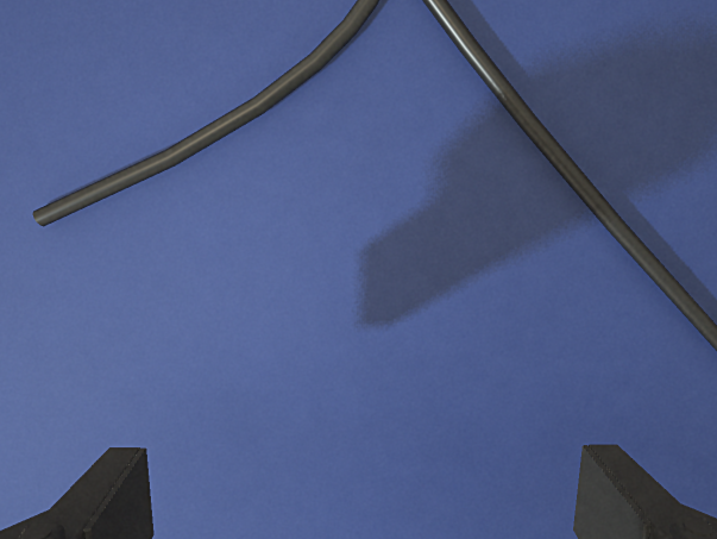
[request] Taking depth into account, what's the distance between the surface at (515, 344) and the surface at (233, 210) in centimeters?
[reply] Approximately 10.1 centimetres.
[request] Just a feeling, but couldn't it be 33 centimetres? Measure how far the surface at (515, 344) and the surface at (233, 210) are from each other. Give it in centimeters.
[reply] Roughly 10.1 centimetres in a straight line.
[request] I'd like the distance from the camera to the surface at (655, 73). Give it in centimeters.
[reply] It's about 15.9 centimetres away.
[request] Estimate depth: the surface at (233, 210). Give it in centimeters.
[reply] 16.4 centimetres or so.
